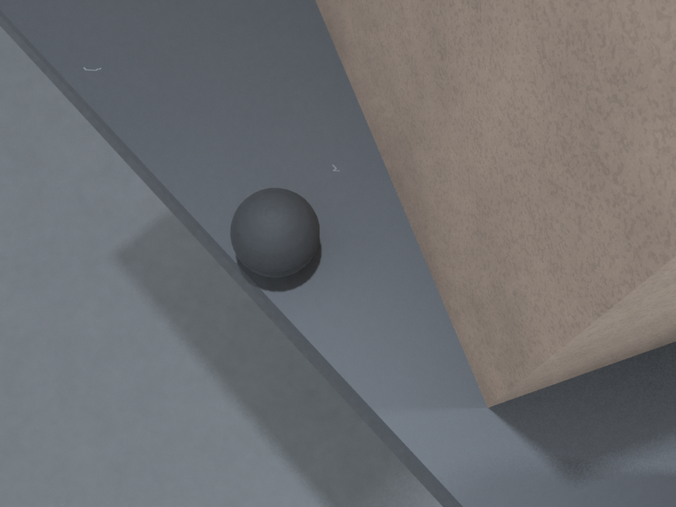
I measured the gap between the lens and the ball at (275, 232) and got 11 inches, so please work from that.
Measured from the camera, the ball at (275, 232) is 11 inches away.
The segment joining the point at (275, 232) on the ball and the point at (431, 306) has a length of 3 inches.
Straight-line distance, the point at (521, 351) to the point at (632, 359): 4 inches.
